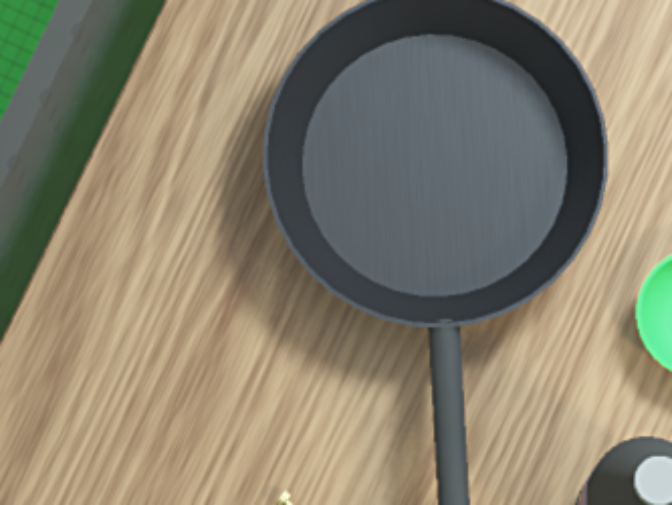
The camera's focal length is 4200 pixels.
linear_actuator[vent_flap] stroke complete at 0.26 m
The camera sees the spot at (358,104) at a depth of 2.95 m.
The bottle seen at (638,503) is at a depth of 2.66 m.
